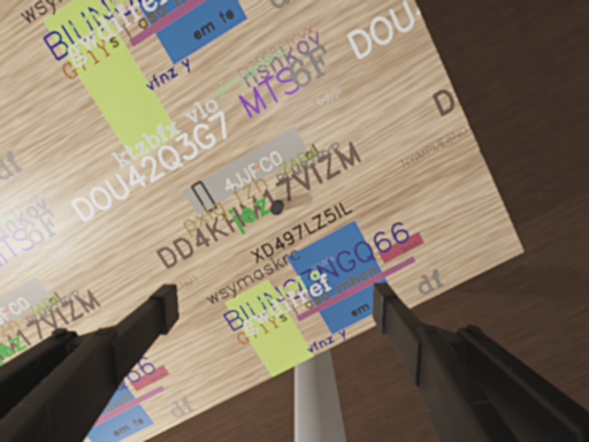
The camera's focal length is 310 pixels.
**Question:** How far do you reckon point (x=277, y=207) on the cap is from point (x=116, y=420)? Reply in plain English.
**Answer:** My estimate is 15.9 inches.

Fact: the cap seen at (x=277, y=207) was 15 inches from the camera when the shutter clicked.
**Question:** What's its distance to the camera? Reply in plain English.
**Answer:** 15 inches.

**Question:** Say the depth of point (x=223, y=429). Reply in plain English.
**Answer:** The depth is 62.5 inches.

